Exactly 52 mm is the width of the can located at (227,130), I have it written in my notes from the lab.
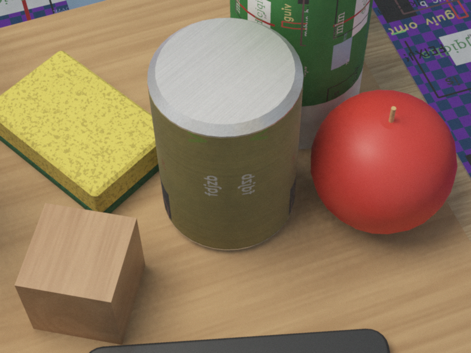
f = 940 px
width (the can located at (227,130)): 52 mm
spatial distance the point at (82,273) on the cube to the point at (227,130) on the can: 74 mm
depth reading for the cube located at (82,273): 330 mm
